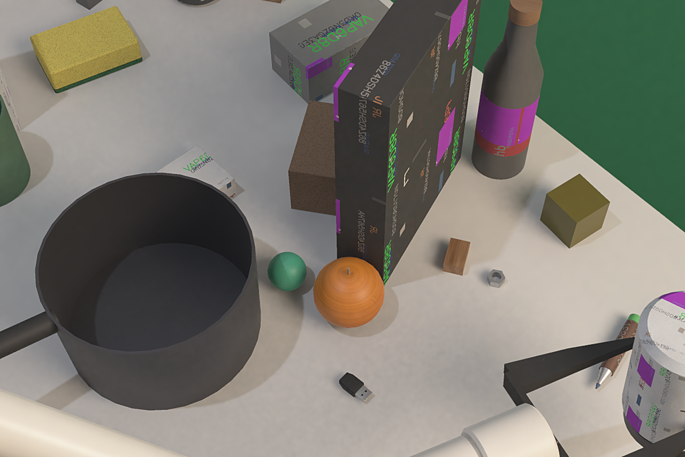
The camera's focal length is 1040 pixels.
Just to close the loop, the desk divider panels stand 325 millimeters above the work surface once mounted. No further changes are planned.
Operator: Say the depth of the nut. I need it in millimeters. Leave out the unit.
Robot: 1065
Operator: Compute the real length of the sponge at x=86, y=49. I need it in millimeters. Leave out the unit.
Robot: 113
